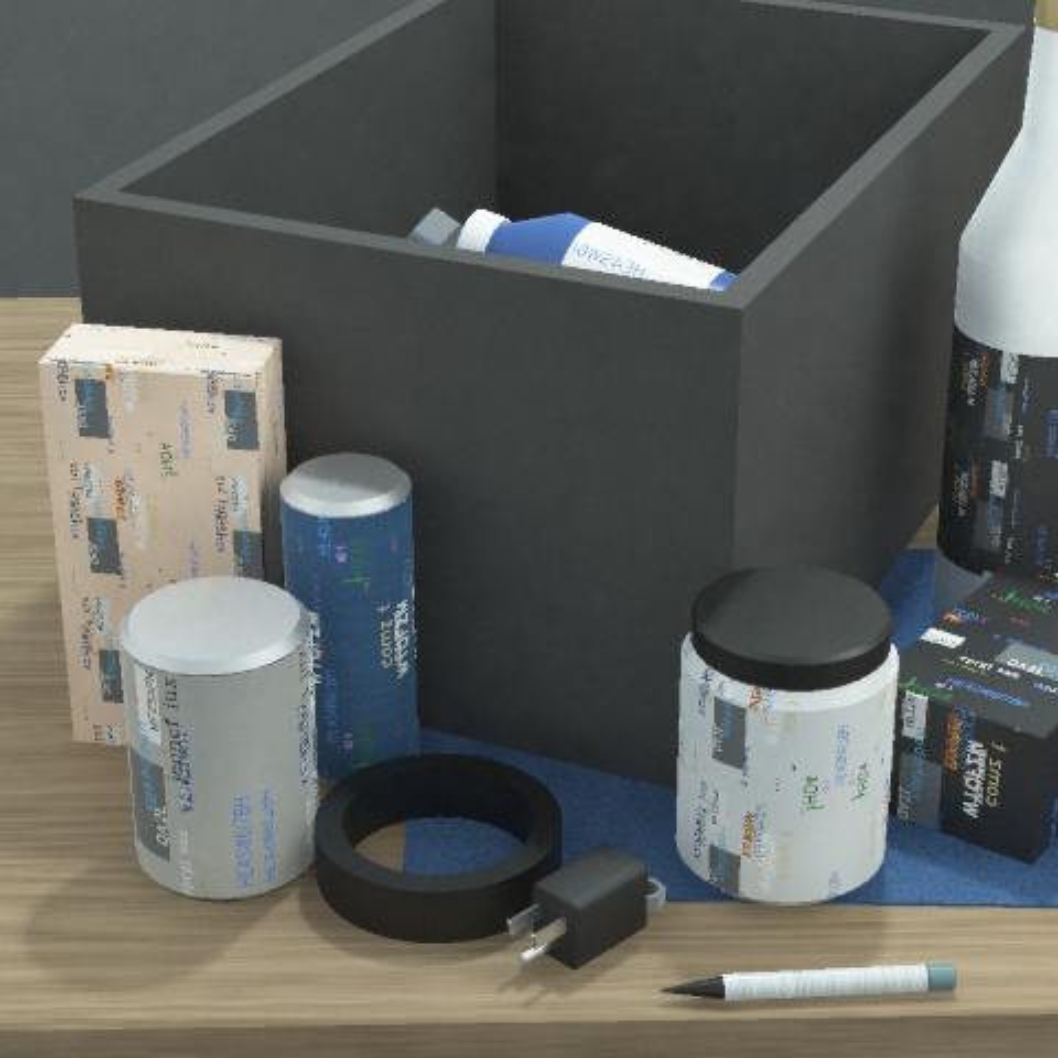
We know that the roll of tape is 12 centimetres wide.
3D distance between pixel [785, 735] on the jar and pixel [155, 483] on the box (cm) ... 35
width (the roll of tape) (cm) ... 12
